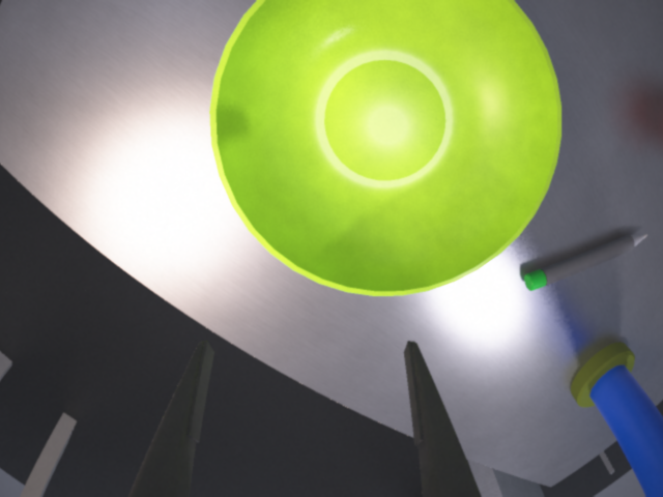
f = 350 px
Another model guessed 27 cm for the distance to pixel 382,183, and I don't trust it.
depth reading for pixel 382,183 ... 20 cm.
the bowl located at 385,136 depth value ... 18.8 cm.
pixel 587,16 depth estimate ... 15.3 cm.
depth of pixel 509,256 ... 23.1 cm.
